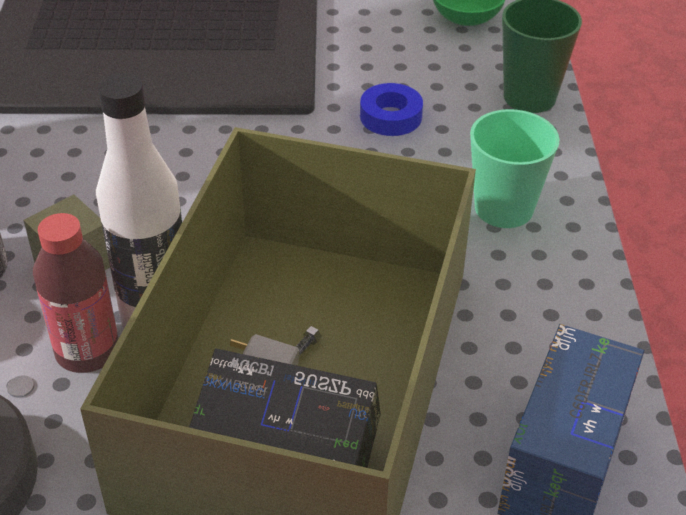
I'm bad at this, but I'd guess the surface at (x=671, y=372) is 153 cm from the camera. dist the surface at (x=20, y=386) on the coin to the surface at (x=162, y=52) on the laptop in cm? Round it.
45 cm
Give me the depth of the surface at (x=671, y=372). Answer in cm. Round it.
167 cm
